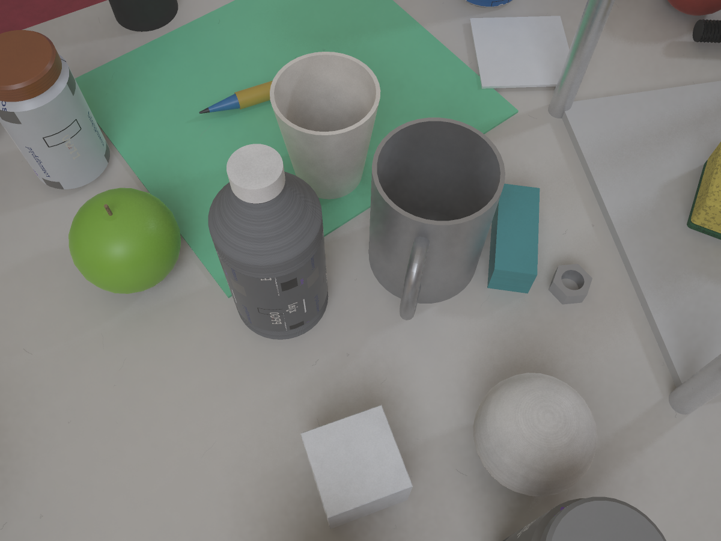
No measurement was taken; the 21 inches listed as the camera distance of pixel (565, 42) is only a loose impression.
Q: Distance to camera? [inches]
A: about 24.4 inches
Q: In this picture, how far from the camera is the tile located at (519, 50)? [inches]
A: about 24.2 inches
